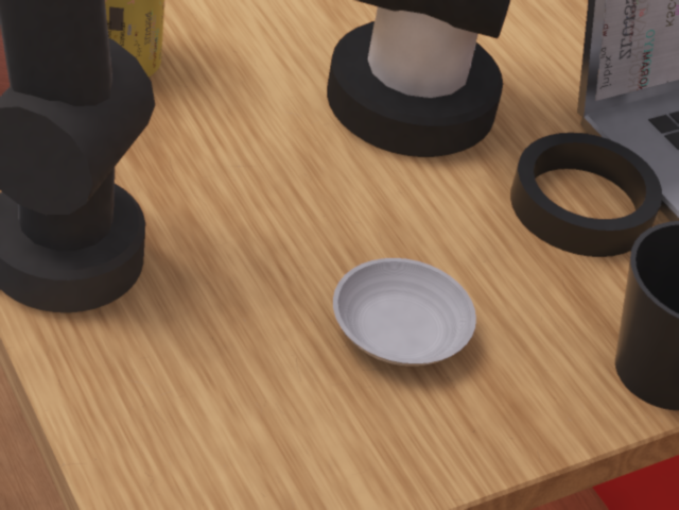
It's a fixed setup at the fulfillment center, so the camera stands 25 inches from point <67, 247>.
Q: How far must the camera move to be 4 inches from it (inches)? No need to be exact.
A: 21 inches
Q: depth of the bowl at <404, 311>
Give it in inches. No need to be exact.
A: Roughly 26 inches
